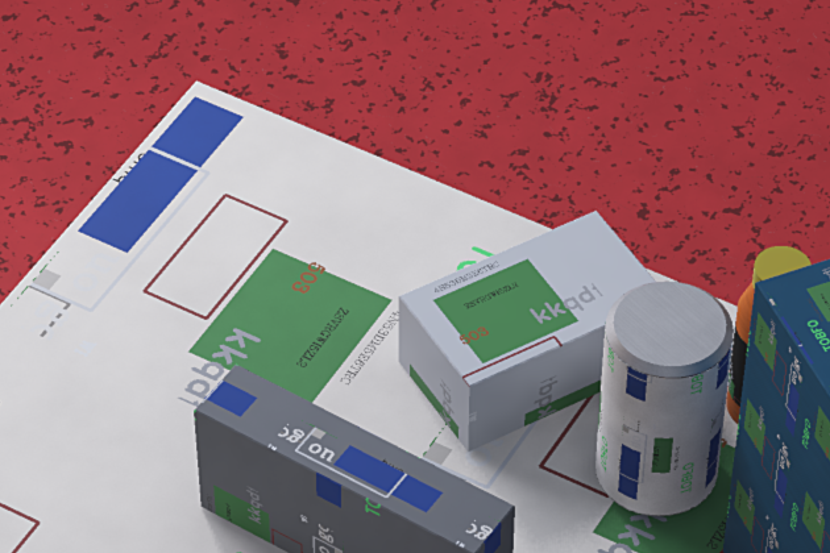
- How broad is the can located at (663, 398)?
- 6 cm.
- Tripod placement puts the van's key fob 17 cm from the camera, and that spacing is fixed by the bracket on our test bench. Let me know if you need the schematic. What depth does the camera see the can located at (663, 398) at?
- 172 cm.
